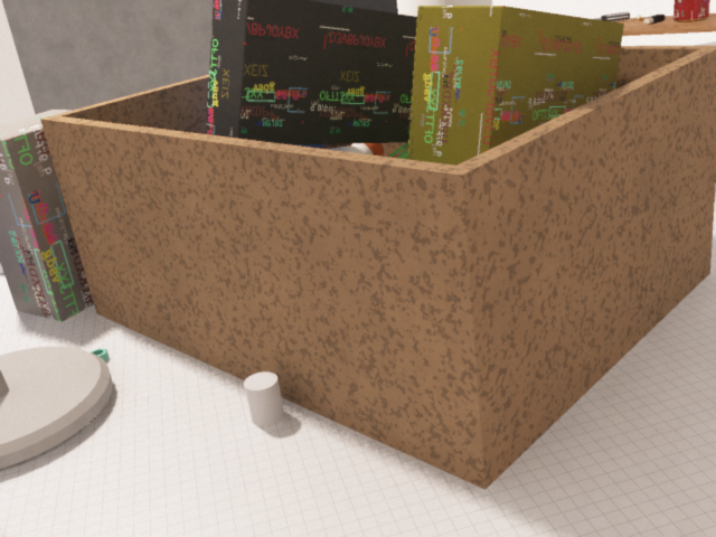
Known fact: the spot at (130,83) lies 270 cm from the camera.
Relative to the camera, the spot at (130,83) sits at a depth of 270 cm.
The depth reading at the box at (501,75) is 43.6 cm.
